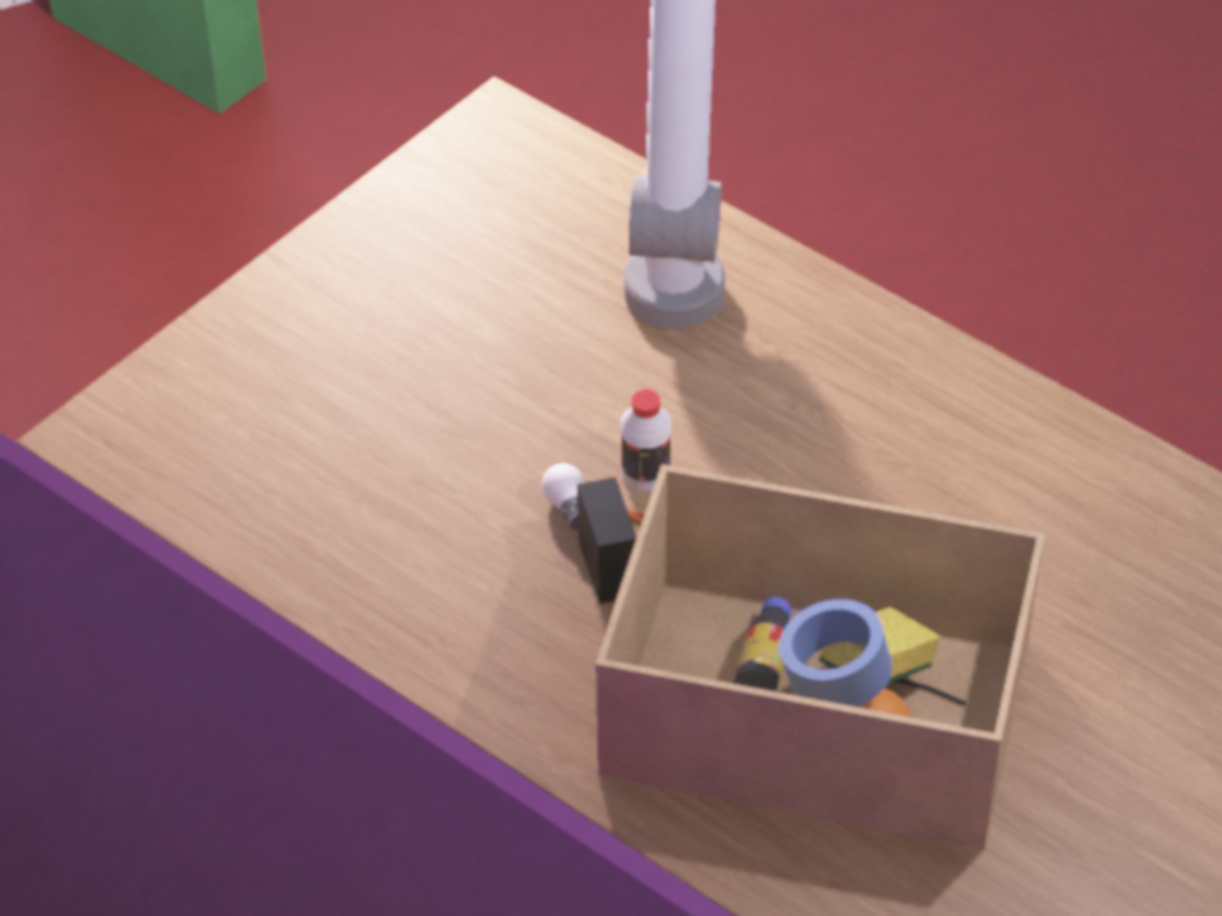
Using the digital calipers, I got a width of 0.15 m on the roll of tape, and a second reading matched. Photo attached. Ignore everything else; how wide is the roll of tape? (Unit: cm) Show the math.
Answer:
True span = 15.0 cm (given)
No estimate is needed, so the answer is 15.0 cm.
